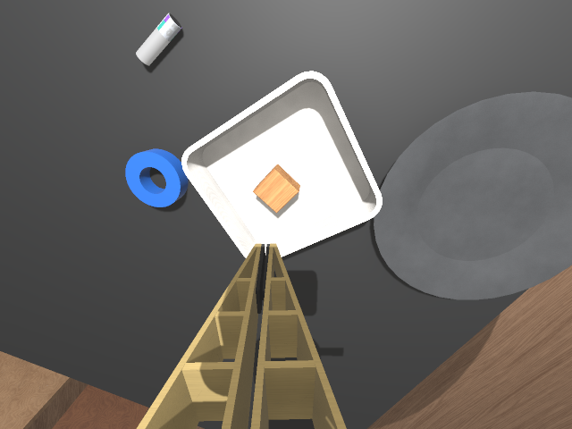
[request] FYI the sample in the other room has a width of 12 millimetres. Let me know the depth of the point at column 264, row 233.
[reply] 315 millimetres
